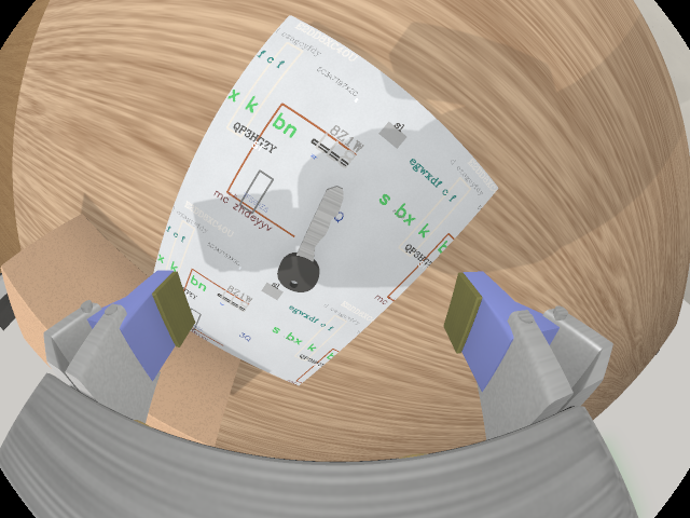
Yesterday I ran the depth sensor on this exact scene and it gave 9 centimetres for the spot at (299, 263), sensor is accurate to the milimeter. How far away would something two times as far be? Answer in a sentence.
Going by the figure you gave, it's 18 centimetres.
